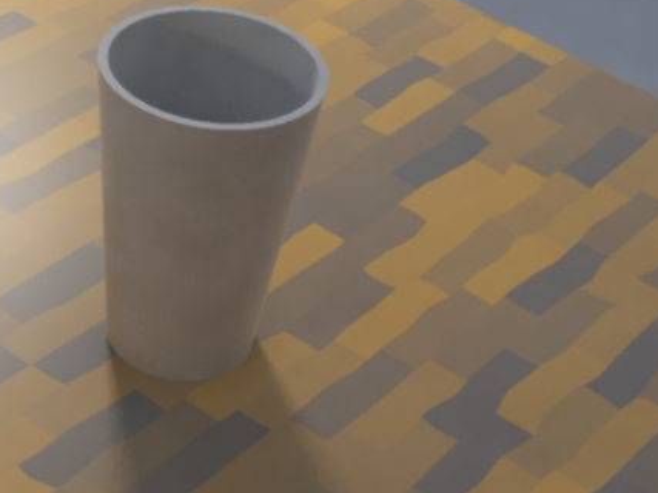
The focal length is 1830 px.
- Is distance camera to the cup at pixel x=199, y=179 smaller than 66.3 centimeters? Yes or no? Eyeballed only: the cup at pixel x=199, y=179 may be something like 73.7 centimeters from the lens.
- yes
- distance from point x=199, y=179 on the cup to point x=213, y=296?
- 5 centimeters
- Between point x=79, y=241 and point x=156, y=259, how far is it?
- 9.4 centimeters
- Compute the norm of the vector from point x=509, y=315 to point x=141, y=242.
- 15.6 centimeters
